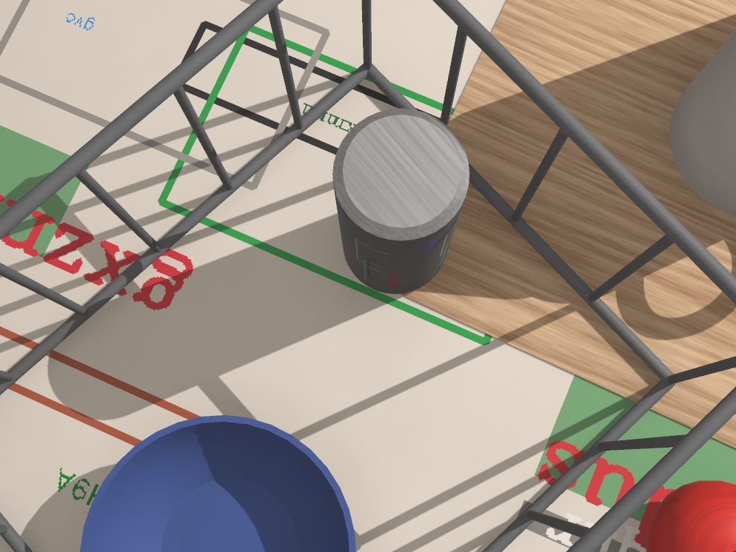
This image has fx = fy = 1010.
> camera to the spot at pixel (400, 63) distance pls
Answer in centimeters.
53.9 centimeters
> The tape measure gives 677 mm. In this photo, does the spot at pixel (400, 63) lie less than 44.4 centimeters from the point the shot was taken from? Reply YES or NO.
NO
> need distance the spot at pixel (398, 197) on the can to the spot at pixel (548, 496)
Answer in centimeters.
23.5 centimeters
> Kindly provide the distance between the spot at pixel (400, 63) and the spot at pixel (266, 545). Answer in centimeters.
32.3 centimeters
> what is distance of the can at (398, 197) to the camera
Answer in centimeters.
48.5 centimeters
